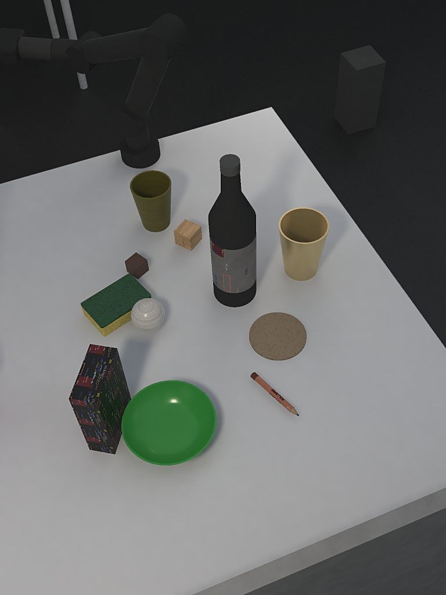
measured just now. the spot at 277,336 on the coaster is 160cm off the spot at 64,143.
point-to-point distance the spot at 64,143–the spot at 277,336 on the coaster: 160cm
